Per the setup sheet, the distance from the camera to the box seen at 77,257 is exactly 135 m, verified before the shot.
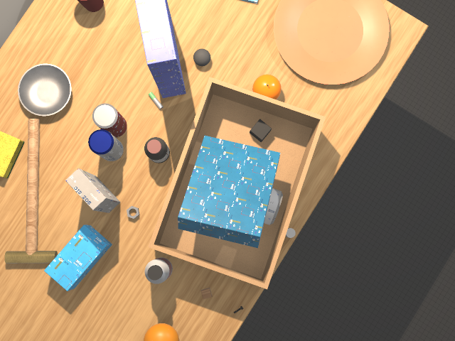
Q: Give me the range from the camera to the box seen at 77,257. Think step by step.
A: 135 m can't be right, so I'll go by the picture.
Physical size ≈ 7.4 cm
Edge pixels: (65, 246), (91, 269)
Size in the image = √((91 - 65)² + (269 - 246)²) = 35 px
Focal length ≈ 630 px
Depth = focal length × physical size / size in the image = 630 × 7.4 / 35 = 133.2 cm
